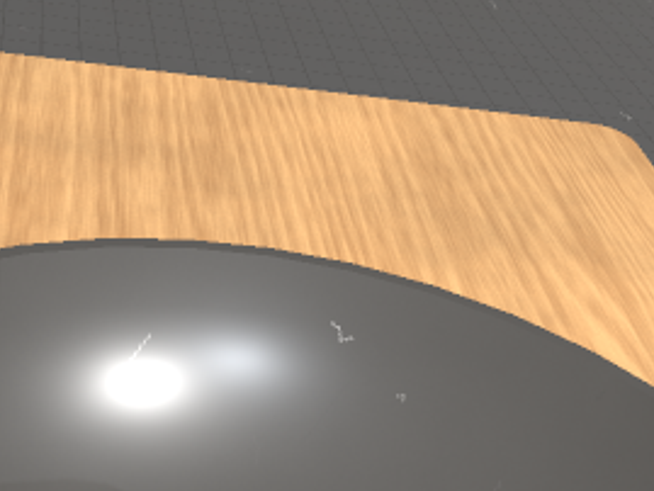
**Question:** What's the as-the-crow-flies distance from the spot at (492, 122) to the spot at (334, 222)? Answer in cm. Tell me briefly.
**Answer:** Around 10 centimetres, point to point.

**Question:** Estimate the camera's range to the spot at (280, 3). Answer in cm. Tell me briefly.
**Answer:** Estimated at 49.9 centimetres.

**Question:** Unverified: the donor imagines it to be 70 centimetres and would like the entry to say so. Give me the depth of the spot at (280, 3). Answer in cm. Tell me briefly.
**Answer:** 49.9 centimetres from the camera.

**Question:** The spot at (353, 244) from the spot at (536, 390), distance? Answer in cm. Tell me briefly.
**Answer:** My estimate is 12.1 centimetres.

